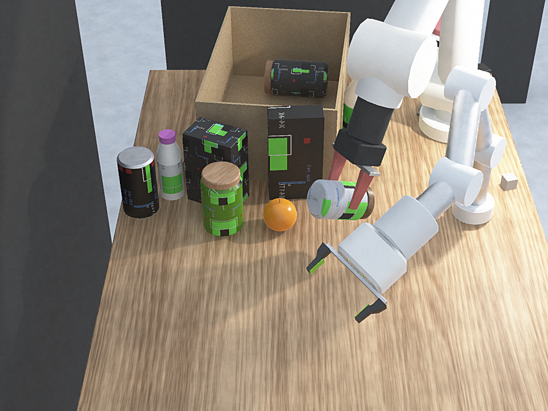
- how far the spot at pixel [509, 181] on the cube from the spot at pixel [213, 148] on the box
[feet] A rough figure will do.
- 2 feet.
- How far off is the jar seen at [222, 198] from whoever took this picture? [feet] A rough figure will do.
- 5 feet.
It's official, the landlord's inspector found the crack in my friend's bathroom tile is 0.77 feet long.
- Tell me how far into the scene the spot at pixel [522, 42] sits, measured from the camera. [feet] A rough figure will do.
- 11 feet.
